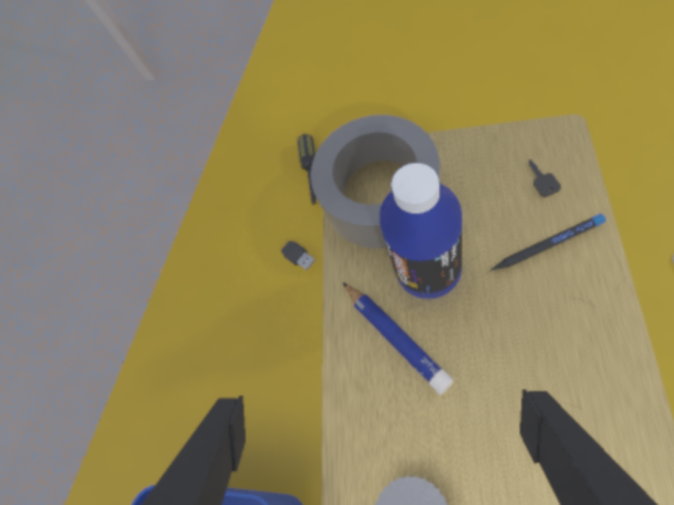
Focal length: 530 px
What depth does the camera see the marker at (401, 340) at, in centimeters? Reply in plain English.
In camera coordinates, the marker at (401, 340) has a depth of 43.1 cm.
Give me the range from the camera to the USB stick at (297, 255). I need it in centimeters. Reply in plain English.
Along the camera's viewing axis, the USB stick at (297, 255) is 48.8 cm out.
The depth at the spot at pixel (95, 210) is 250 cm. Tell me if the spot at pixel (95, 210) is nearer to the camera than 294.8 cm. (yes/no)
Yes
